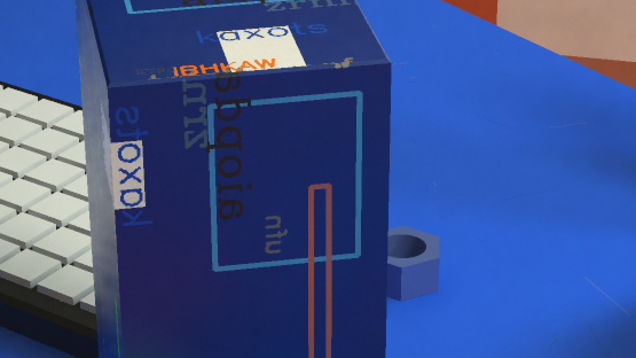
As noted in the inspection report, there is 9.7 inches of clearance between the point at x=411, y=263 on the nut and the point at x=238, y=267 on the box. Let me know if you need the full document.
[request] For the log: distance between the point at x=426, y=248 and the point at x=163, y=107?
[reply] 11.5 inches
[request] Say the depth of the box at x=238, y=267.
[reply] 21 inches
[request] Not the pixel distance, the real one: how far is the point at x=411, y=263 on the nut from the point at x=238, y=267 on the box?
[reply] 9.7 inches
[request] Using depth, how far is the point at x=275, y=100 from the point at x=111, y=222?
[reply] 2.4 inches
